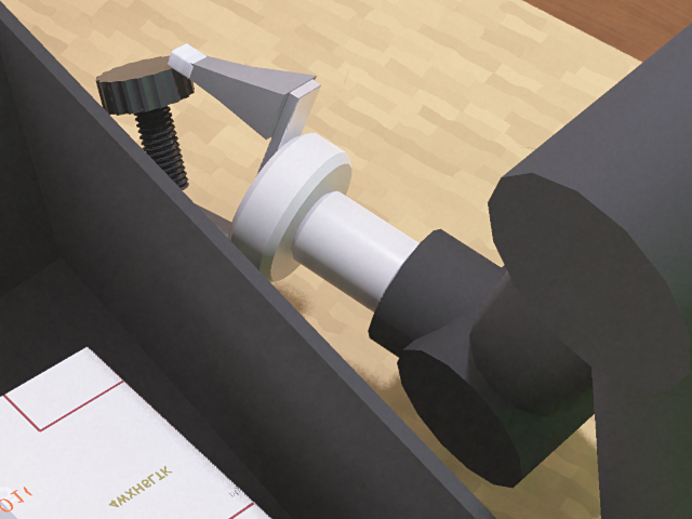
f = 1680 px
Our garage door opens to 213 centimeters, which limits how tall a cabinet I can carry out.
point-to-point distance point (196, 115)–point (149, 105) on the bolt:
18 centimeters
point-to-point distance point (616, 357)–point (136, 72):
39 centimeters
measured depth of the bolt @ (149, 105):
84 centimeters
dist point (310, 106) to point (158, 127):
9 centimeters
